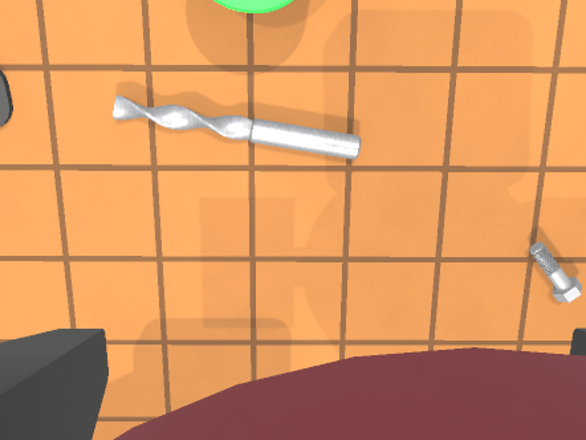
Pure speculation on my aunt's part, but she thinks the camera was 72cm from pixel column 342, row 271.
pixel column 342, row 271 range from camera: 25.3cm
